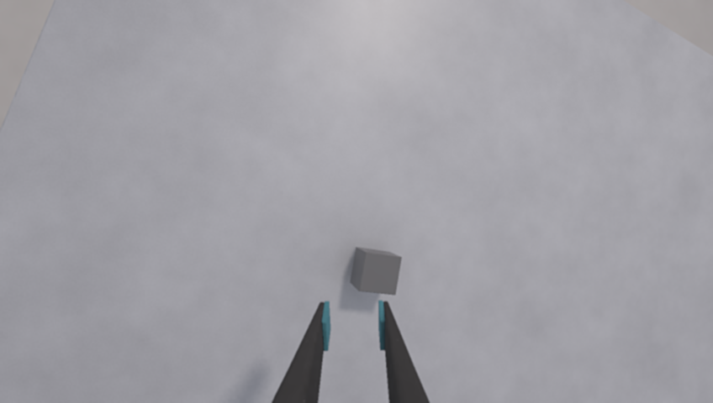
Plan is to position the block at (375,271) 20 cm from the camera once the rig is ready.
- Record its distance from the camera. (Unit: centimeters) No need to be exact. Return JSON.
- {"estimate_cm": 24}
